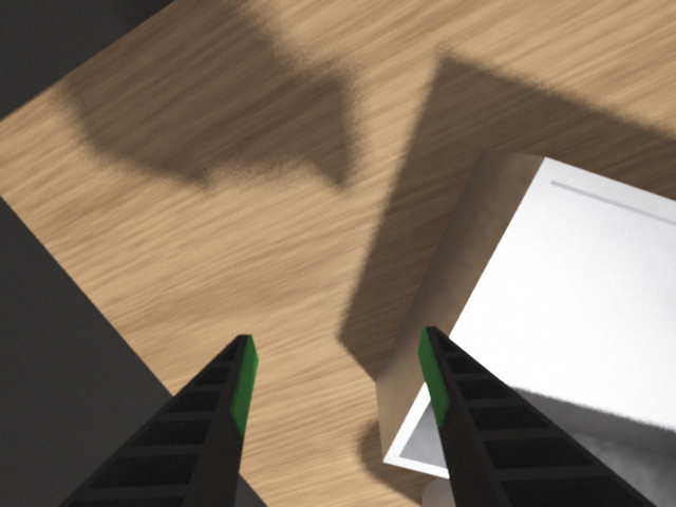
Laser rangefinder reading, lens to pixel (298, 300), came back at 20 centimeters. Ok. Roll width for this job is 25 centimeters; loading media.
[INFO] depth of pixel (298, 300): 20 centimeters
